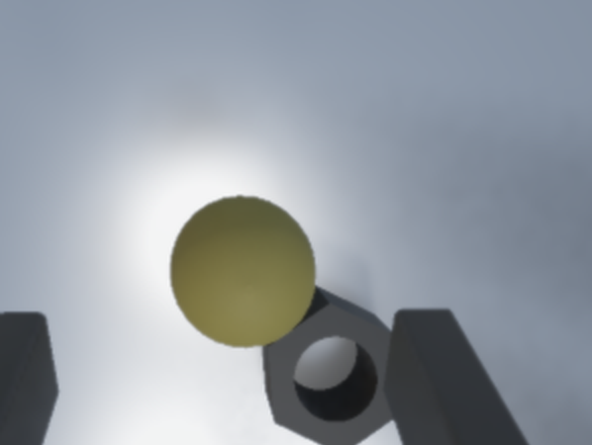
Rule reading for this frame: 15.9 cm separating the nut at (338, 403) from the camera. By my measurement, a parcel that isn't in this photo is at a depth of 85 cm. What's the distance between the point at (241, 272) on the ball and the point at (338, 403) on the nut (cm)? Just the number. 5.8
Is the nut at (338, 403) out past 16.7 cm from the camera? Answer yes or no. no
